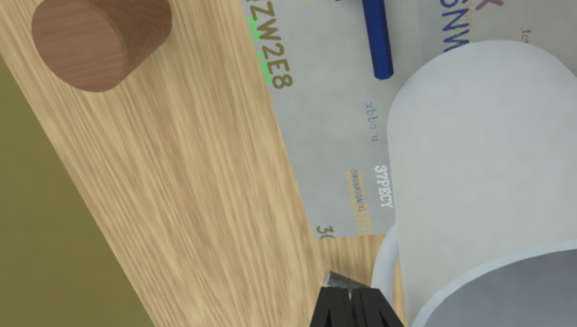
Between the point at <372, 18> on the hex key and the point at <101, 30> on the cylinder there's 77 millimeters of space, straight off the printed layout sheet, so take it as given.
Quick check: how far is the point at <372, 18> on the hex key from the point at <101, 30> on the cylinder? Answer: 77 millimeters
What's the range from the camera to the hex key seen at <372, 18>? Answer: 124 millimeters
